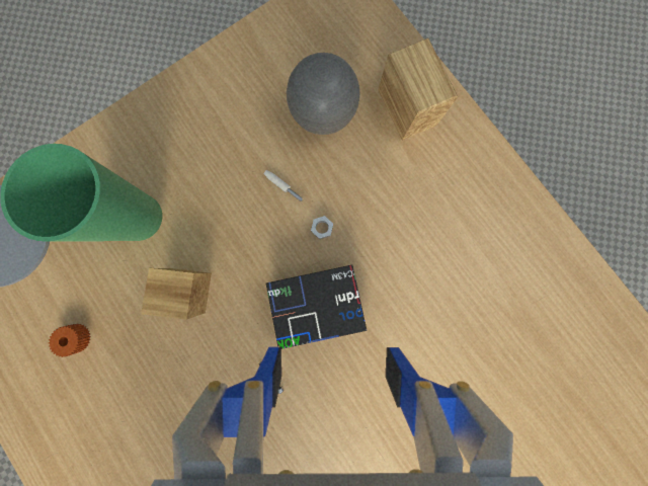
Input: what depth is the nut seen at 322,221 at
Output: 284 millimeters.
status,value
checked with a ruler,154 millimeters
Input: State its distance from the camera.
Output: 154 millimeters.
